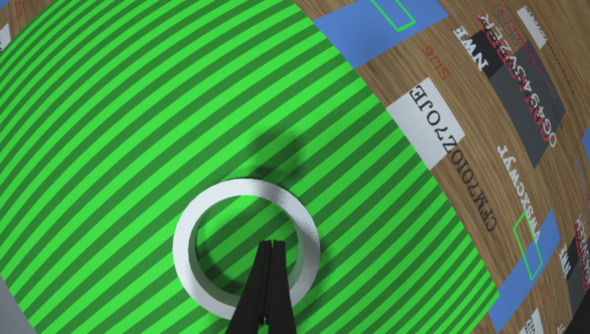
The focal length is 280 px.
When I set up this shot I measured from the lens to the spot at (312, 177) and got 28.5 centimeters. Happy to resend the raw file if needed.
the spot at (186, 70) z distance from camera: 27.5 centimeters.
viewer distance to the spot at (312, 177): 28.5 centimeters.
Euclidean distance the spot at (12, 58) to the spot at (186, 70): 28.9 centimeters.
